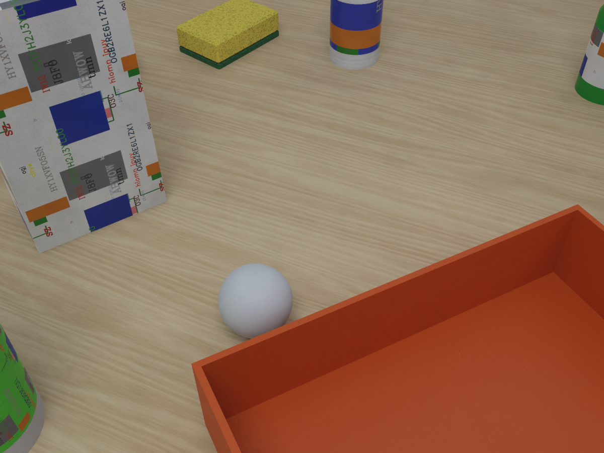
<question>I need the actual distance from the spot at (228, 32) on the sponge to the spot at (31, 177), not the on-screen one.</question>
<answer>26.9 cm</answer>
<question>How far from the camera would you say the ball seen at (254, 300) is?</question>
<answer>35.2 cm</answer>
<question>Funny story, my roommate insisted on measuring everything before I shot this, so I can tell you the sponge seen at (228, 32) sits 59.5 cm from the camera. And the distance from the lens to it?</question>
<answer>59.5 cm</answer>
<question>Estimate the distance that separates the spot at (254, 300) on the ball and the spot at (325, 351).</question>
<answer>4.7 cm</answer>
